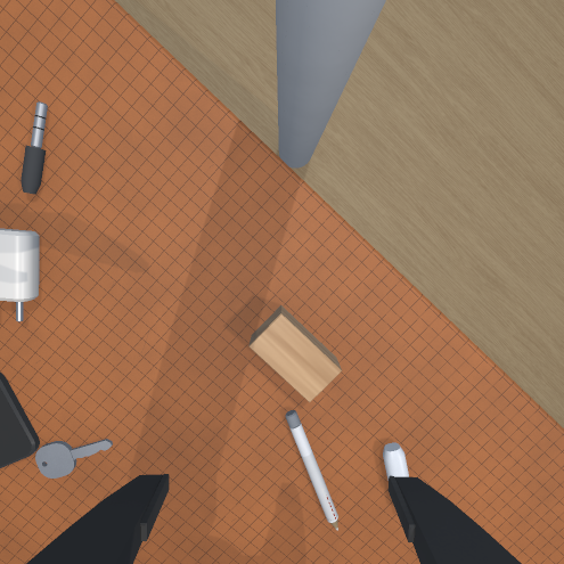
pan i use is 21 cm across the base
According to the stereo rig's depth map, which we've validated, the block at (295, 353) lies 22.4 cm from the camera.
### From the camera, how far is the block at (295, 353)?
22.4 cm

